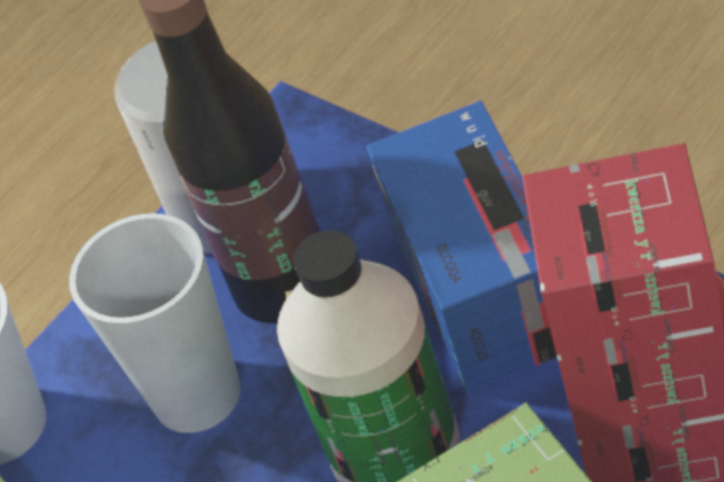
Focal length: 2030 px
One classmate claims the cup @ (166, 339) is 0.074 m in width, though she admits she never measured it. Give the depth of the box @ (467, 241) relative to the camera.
1.045 m.

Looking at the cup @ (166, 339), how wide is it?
0.062 m.

